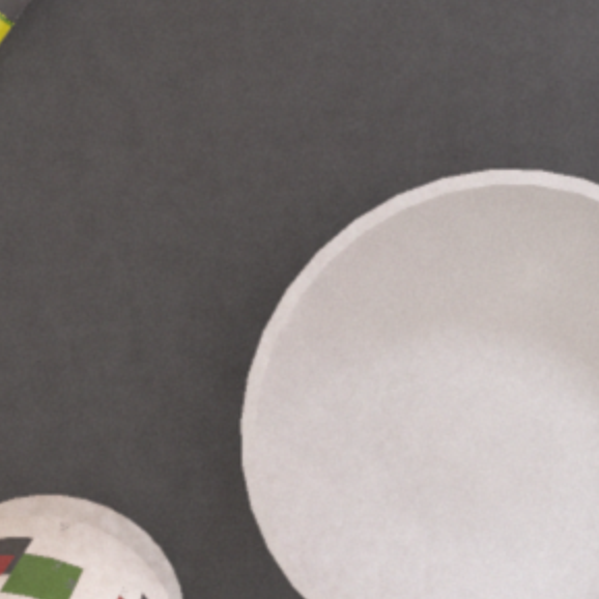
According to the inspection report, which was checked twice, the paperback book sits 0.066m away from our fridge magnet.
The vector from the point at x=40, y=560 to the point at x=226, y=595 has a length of 0.061m.
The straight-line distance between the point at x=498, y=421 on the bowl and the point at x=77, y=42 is 0.134m.
